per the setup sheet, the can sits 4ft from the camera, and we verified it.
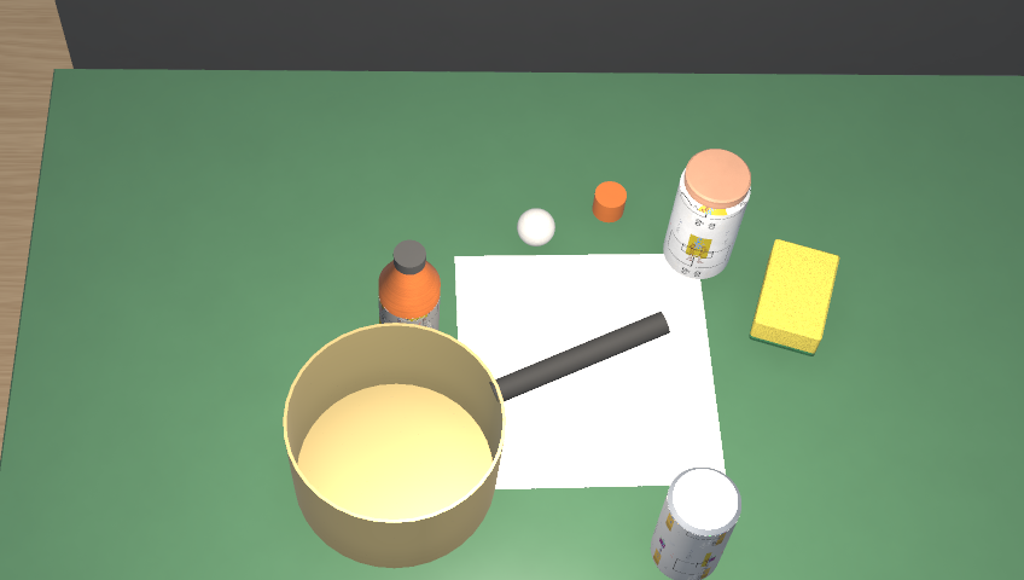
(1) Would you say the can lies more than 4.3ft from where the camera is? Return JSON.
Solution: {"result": false}
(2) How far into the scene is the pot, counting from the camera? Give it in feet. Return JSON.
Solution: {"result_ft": 4.4}
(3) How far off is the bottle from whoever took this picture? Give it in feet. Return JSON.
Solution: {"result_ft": 4.2}
